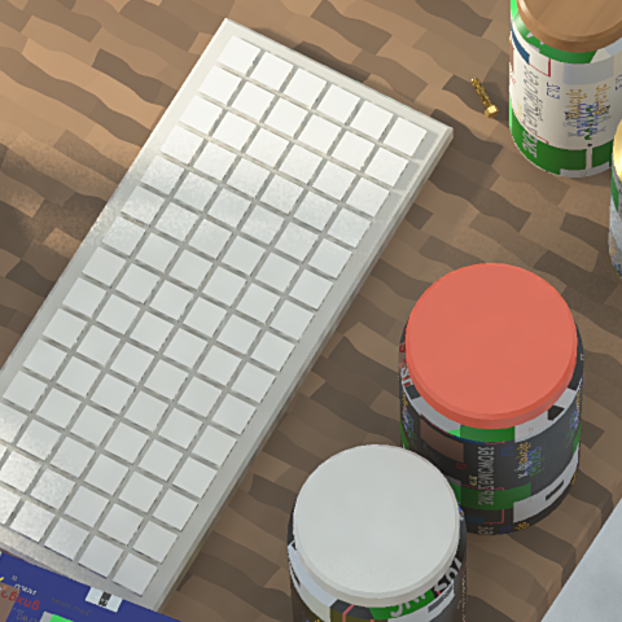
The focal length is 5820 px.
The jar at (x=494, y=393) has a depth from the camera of 269 cm.
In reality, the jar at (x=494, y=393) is 8 cm wide.
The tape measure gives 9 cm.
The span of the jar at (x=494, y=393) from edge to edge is 9 cm.
